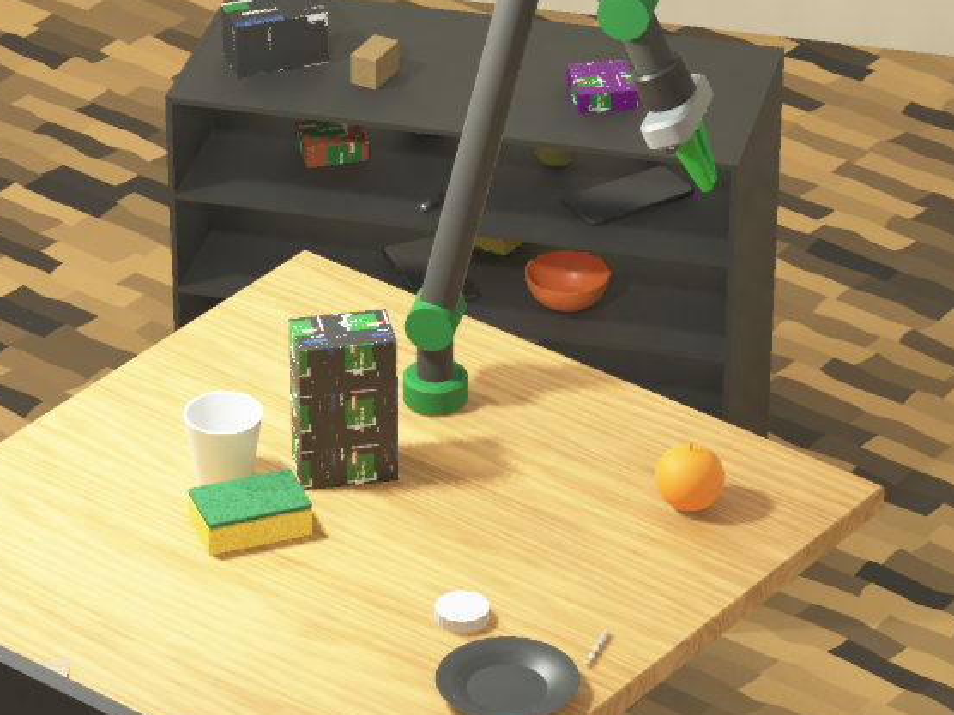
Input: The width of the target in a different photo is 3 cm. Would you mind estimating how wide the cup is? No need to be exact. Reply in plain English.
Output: The true width of the cup is 7 cm.
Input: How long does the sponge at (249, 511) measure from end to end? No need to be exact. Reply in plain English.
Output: The longest visible dimension of the sponge at (249, 511) is 12 cm.
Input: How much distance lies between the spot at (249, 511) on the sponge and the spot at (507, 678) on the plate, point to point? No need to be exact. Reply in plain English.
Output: As the crow flies, the spot at (249, 511) on the sponge to the spot at (507, 678) on the plate is 35 cm.
